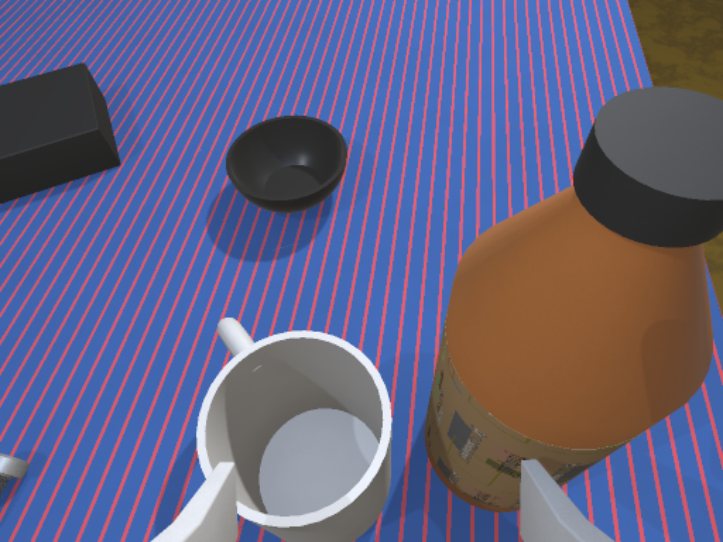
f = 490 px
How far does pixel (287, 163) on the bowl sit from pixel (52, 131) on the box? 0.167 metres
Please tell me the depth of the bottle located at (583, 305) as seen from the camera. 0.106 metres
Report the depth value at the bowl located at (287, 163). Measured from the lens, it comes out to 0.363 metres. 0.363 metres
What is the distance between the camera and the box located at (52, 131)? 0.348 metres
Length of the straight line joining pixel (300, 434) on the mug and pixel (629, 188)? 0.209 metres
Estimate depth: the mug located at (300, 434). 0.252 metres
